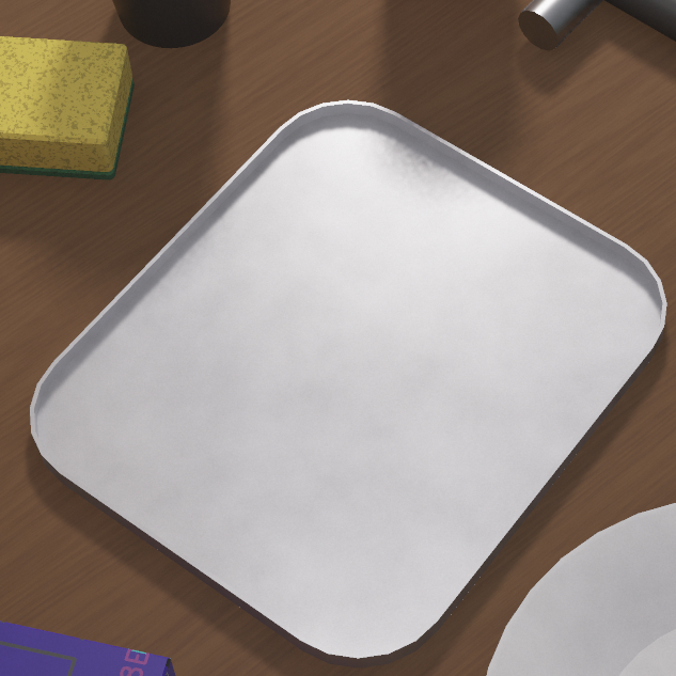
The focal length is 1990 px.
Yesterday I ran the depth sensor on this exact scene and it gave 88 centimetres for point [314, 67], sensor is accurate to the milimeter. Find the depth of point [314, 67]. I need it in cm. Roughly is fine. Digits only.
88
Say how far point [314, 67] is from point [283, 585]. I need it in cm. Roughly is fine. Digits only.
25
